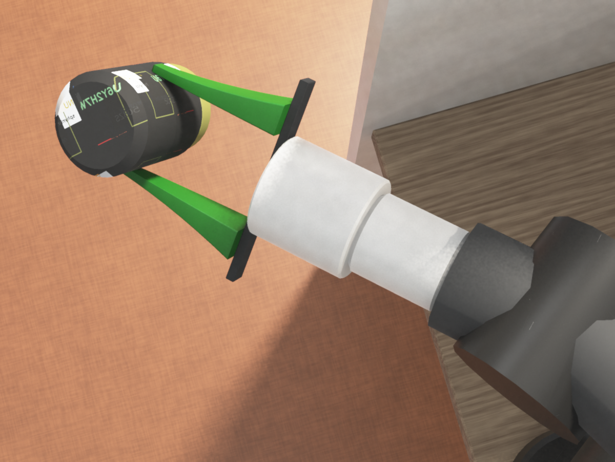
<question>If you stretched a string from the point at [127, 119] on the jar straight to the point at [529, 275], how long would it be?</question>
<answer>~0.246 meters.</answer>
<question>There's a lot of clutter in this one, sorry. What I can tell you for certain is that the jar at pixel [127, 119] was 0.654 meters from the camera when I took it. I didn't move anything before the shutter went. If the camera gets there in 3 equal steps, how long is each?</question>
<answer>0.218 meters.</answer>
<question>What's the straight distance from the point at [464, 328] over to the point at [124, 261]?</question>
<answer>~1.152 meters.</answer>
